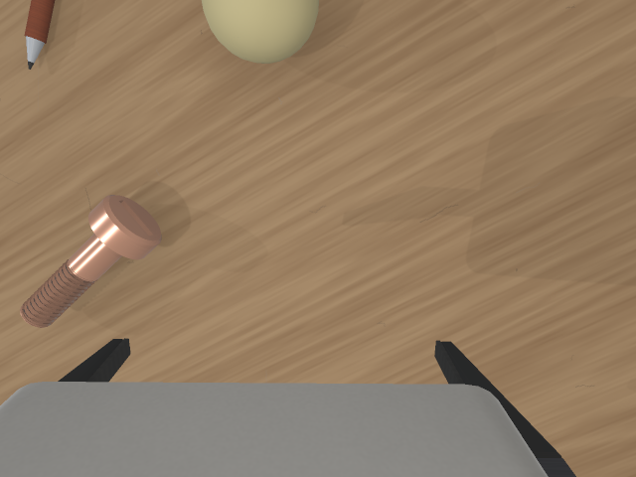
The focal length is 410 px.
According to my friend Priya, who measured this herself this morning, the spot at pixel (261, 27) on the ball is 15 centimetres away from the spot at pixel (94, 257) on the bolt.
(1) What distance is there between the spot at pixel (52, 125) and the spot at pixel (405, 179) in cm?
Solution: About 22 centimetres.
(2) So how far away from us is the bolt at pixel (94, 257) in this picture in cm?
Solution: About 23 centimetres.
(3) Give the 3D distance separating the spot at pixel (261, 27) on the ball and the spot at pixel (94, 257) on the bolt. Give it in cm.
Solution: 15 centimetres.
